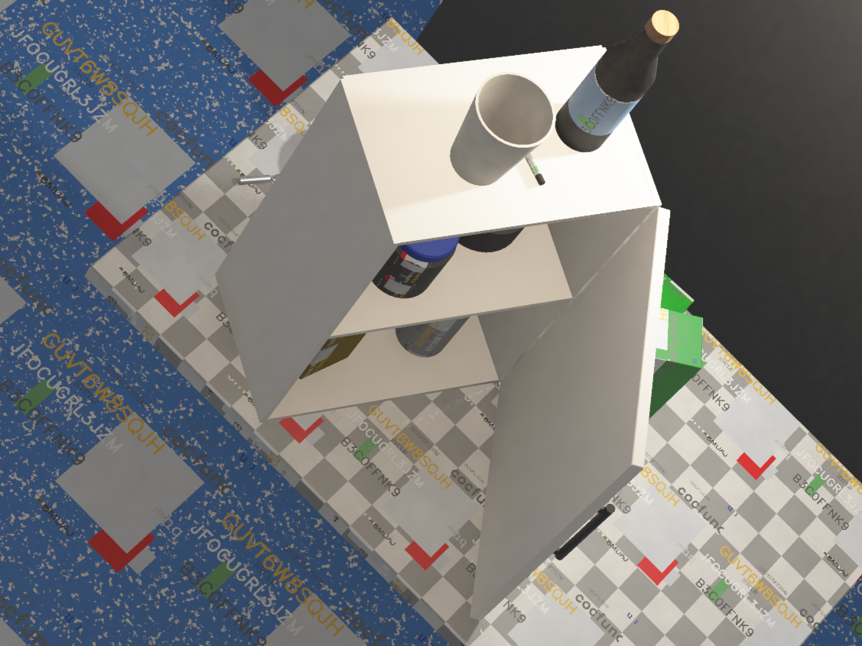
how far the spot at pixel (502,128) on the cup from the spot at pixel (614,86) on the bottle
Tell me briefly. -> Just about 0.14 metres.
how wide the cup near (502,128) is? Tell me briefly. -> Probably around 0.08 metres.
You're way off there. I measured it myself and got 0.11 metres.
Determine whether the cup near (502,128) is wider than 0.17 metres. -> no
